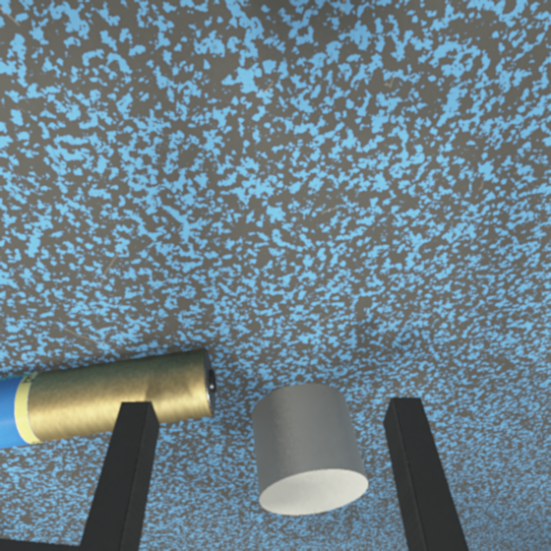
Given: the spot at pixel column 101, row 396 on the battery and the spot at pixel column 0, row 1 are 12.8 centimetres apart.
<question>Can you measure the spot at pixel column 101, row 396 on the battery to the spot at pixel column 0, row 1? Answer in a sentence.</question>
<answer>I get 12.8 centimetres.</answer>
